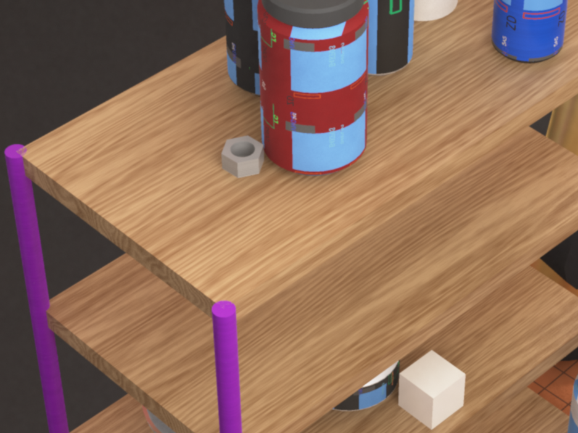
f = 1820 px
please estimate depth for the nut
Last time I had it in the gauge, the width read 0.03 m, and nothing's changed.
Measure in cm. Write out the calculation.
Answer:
Real size ≈ 3.0 cm, as given
Endpoints: (221, 156), (263, 156)
Size in pixels = 263 − 221 = 42 px
Depth = focal length × real size ÷ size in pixels = 1820 × 3.0 ÷ 42 = 130.0 cm
